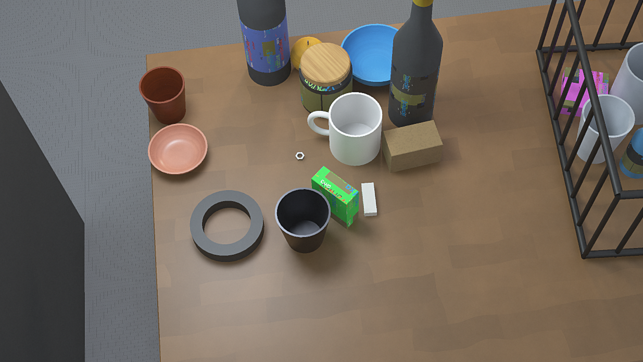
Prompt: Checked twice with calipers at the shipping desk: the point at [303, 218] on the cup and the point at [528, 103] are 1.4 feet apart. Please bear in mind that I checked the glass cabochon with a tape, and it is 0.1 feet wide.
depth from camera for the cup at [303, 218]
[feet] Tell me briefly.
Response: Depth: 4.3 feet.

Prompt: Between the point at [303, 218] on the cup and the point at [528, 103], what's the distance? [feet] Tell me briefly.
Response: 1.4 feet, going by the figure you gave.

